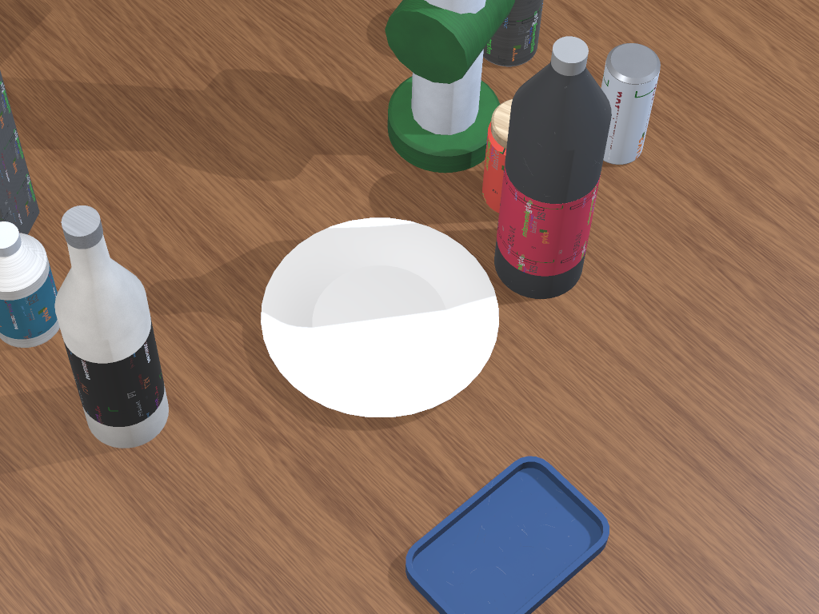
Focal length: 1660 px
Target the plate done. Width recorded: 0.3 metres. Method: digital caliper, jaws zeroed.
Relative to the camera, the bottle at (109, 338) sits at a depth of 1.81 metres.
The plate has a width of 0.3 metres.
